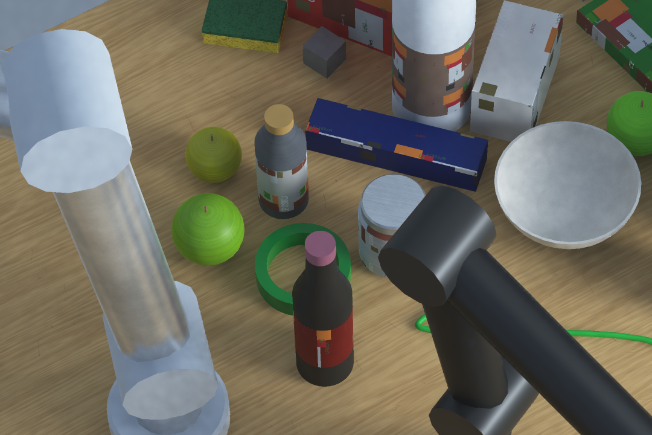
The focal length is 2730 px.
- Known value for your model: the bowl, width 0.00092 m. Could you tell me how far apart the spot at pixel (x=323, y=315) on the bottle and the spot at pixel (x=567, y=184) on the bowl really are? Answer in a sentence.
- I get 0.38 m.
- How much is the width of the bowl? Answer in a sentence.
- I think there's been a mix-up: it looks like 0.15 m, not 0.00092 m.
